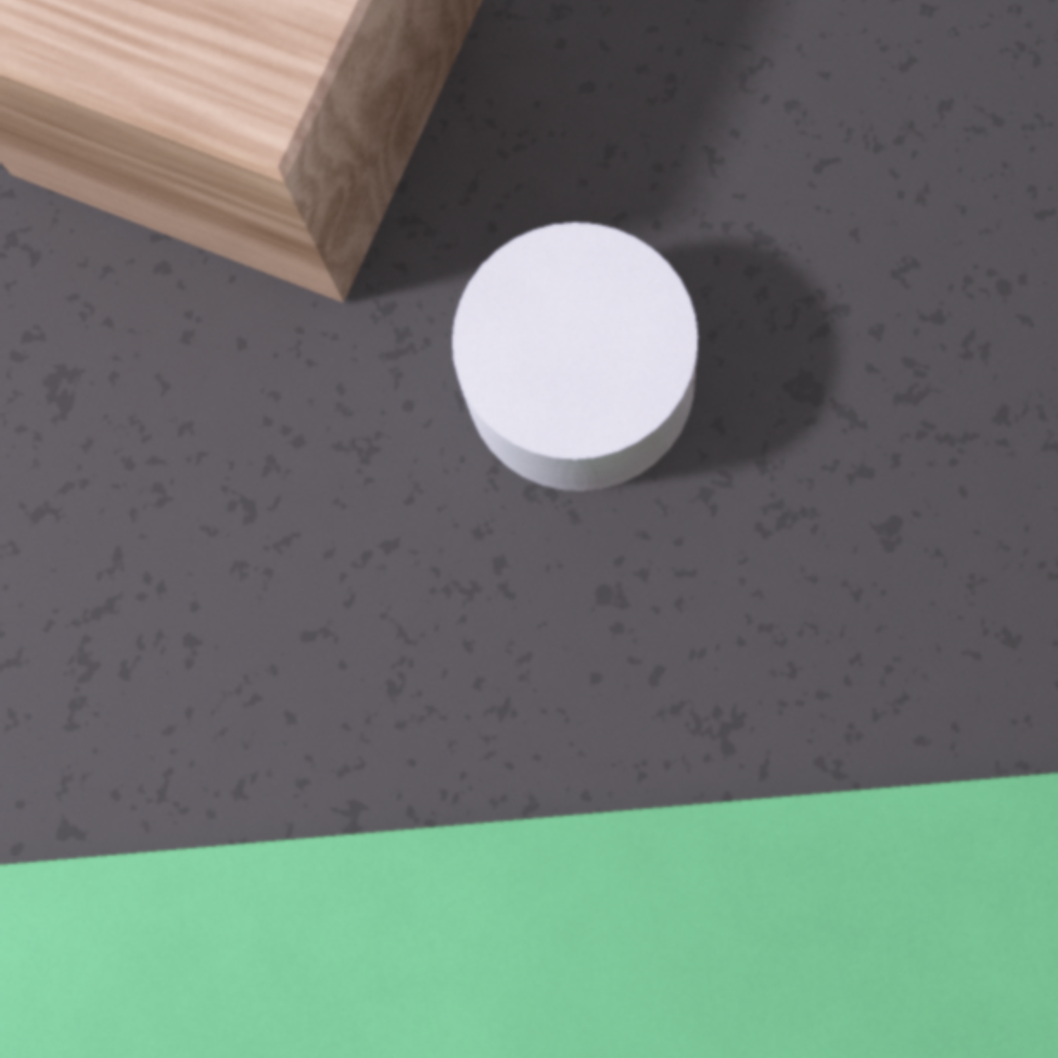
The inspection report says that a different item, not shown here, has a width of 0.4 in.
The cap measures 1.4 in across.
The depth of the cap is 12.6 in.
